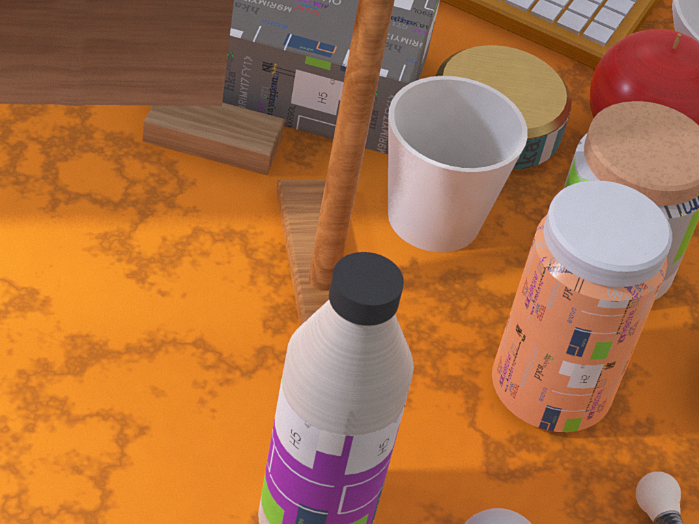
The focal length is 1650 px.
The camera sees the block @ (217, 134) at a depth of 96.9 centimetres.
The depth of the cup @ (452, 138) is 96.5 centimetres.
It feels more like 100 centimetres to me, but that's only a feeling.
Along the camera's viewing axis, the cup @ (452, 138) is 96.5 centimetres out.
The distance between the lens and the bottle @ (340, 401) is 70.6 centimetres.
